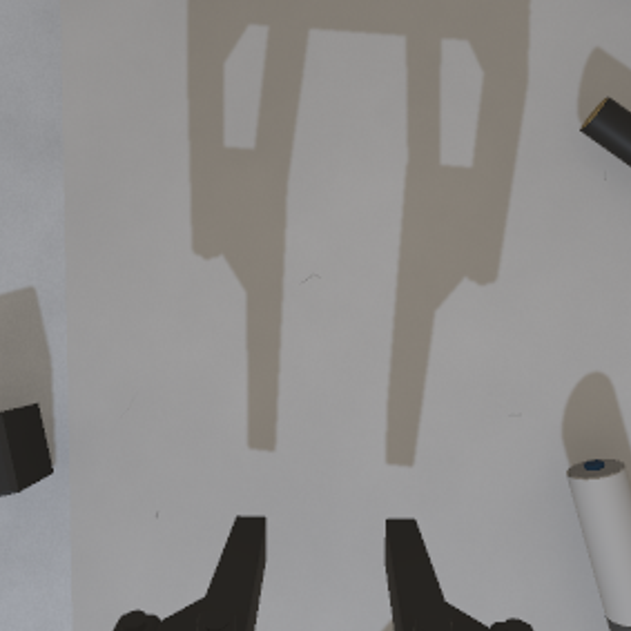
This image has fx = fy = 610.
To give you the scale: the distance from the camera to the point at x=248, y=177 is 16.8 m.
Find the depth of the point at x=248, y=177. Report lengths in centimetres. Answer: I think there's been a mix-up: it looks like 16.8 centimeters, not 16.8 m.
